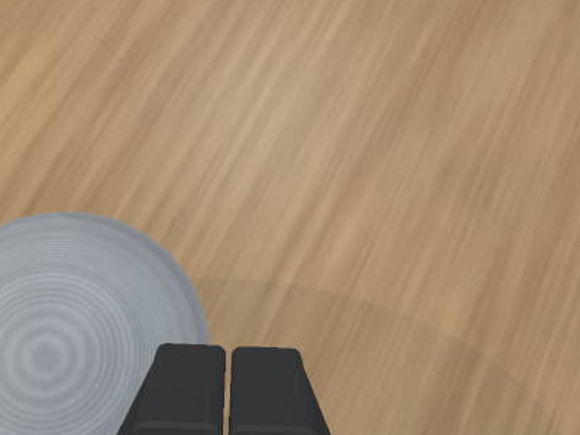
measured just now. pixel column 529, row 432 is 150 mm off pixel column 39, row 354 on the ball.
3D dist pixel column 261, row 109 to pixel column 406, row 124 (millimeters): 48
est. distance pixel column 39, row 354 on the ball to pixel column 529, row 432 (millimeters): 150
